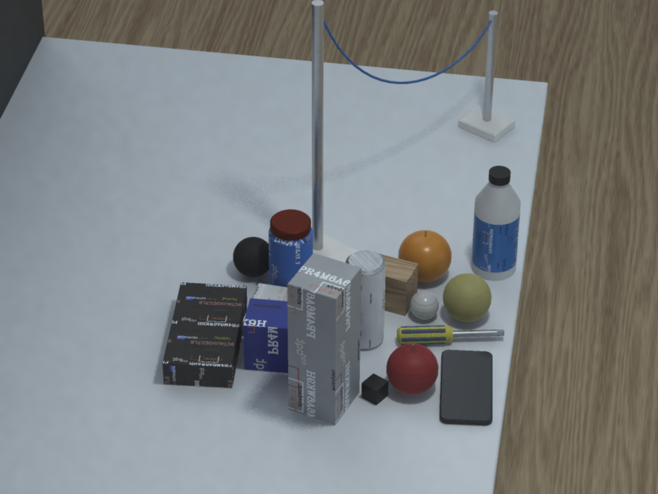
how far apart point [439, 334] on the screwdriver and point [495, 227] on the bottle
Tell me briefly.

0.18m

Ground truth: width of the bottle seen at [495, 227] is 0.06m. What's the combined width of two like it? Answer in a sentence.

It works out to 0.12m.

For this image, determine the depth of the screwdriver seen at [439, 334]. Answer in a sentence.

It's 2.65m away.

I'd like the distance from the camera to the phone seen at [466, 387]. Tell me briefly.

2.58m from the camera.

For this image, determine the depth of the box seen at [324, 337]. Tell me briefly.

2.46m.

